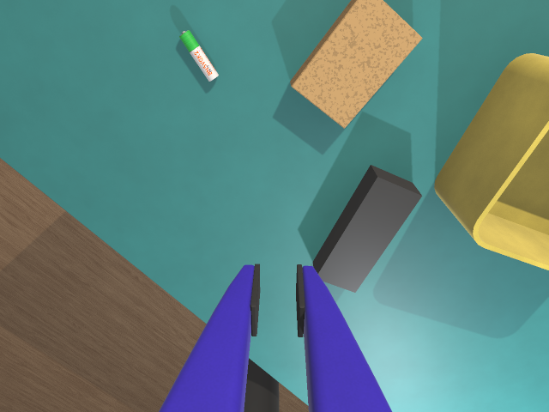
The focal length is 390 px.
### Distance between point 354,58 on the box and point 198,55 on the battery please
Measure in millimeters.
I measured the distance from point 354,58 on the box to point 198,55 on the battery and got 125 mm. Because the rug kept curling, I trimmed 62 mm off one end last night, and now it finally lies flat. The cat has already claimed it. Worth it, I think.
125

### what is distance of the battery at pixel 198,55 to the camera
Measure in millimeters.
318

